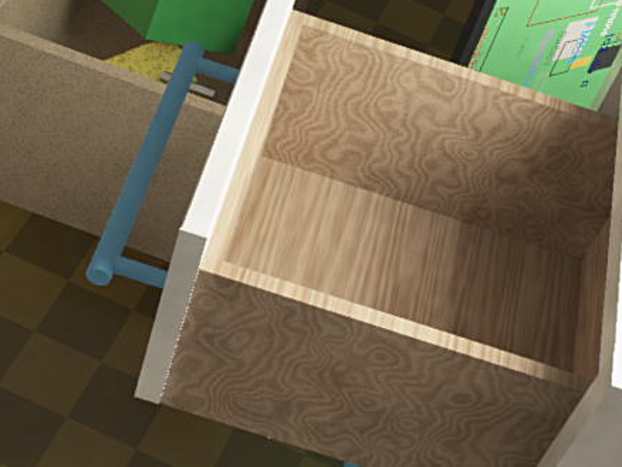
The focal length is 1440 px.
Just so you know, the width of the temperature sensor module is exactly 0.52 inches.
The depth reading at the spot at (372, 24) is 55 inches.
